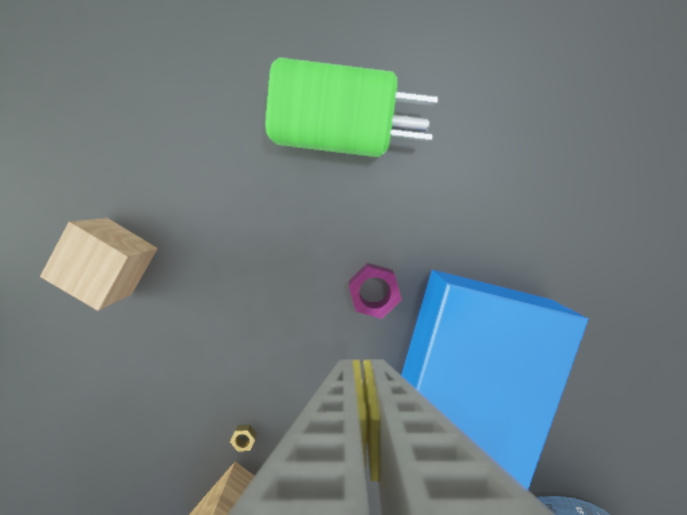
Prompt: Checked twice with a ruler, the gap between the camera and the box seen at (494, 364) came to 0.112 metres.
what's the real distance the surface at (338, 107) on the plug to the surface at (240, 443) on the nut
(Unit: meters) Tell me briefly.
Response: 0.111 metres

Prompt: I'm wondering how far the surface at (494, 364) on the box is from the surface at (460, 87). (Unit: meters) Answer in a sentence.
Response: It comes to 0.08 metres.

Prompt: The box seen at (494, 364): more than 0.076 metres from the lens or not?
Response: Yes

